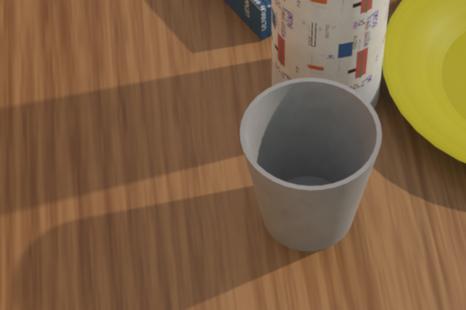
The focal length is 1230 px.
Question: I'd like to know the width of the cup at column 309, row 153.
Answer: about 0.081 metres

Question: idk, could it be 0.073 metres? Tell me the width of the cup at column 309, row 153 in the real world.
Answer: about 0.081 metres

